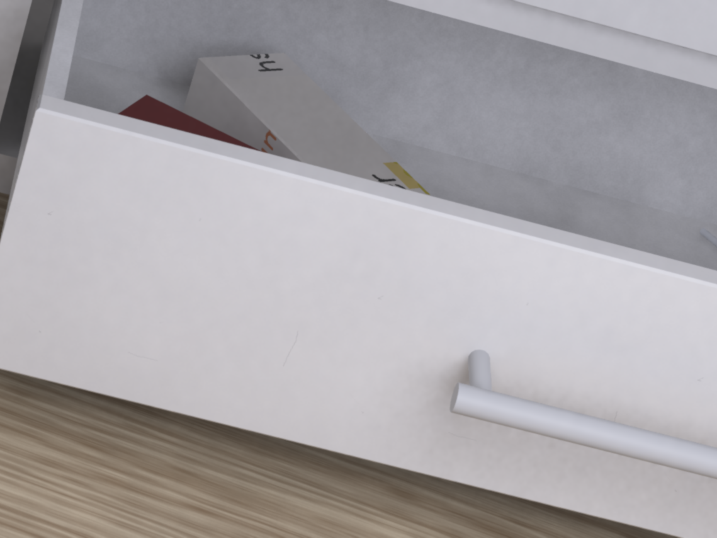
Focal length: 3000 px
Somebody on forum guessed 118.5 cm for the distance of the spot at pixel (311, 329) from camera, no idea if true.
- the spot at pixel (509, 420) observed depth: 105.7 cm.
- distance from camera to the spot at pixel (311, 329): 108 cm.
